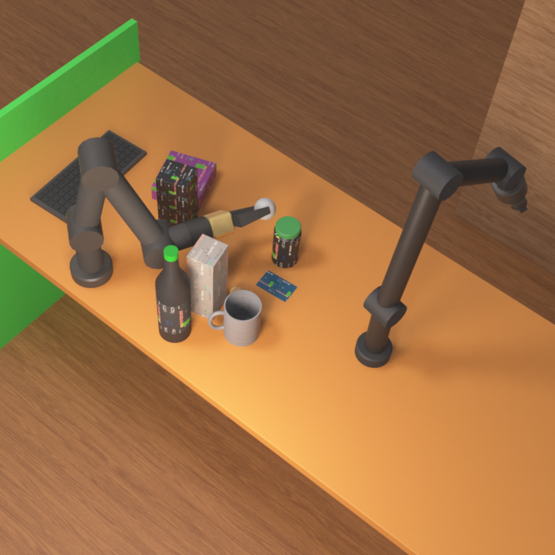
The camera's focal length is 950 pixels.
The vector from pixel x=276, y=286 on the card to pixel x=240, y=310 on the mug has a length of 0.13 m.
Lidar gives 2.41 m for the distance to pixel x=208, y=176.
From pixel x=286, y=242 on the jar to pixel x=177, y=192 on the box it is 0.28 m.
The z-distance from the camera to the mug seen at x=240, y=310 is 2.2 m.
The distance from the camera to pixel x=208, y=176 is 2.41 m.
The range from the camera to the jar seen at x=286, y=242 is 2.22 m.
